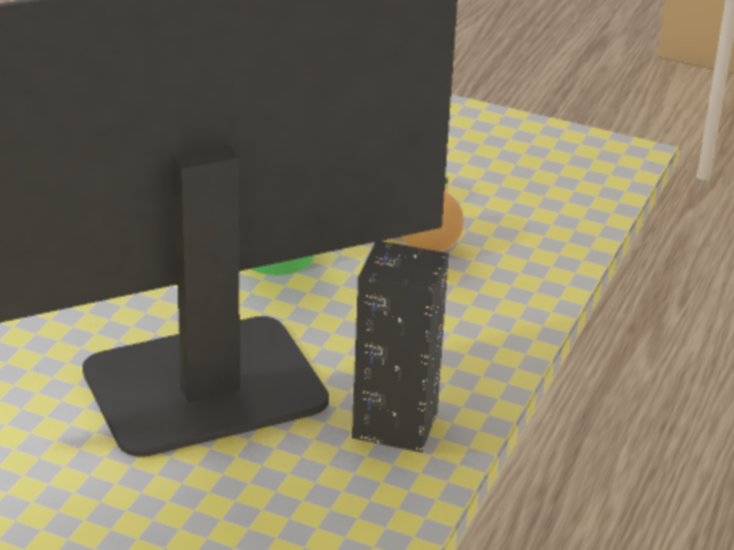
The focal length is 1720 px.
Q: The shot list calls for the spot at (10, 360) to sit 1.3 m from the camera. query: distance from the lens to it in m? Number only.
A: 1.77
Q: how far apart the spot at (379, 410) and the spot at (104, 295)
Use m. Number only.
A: 0.29
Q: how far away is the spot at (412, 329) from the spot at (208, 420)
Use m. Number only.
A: 0.24
